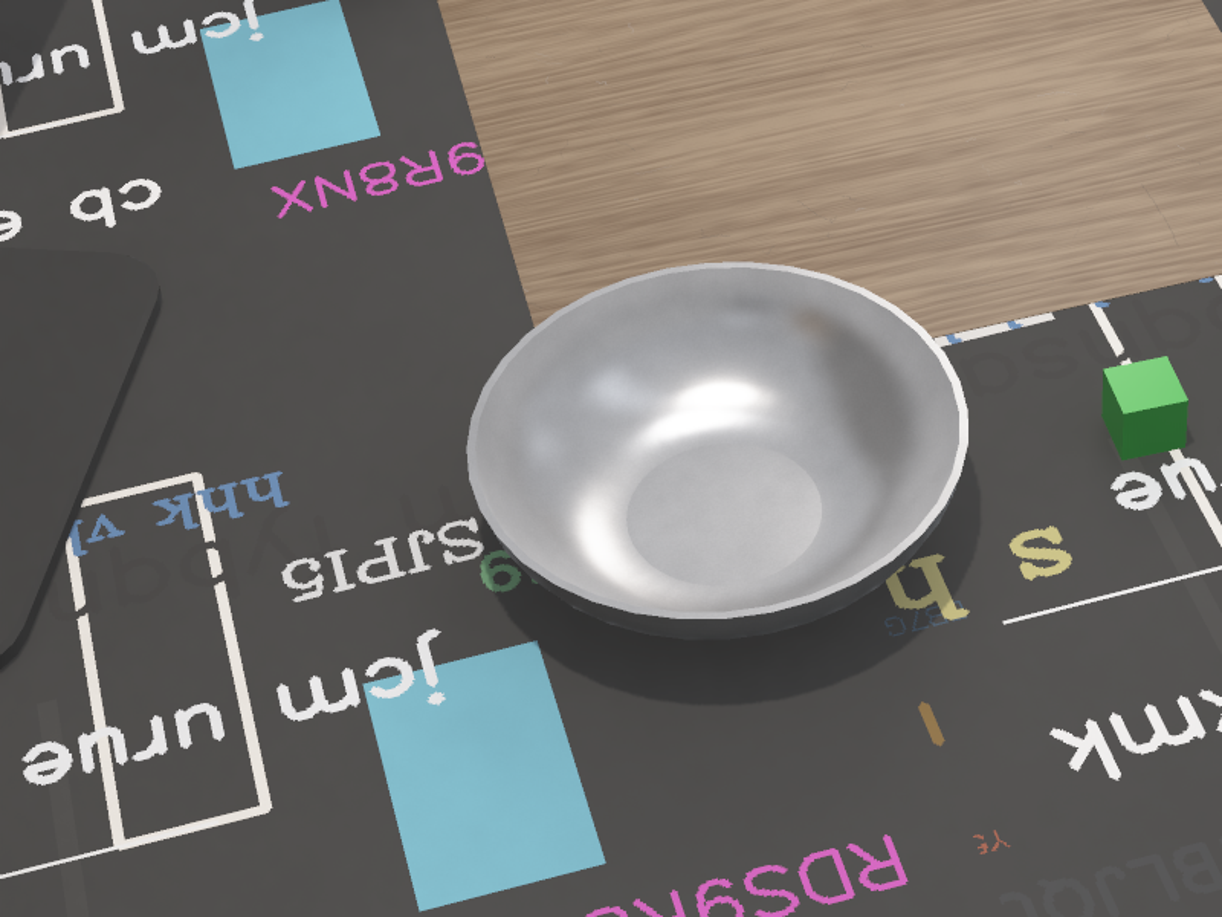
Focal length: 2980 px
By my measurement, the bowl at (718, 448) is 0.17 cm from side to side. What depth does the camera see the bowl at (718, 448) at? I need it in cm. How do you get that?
0.17 cm can't be right, so I'll go by the picture.
Real span ≈ 17.1 cm
Edge pixels: (468, 450), (966, 450)
Span in the image = 966 - 468 = 498 px
Distance from the camera = focal length × real span / span in the image = 2980 × 17.1 / 498 = 102.3 cm
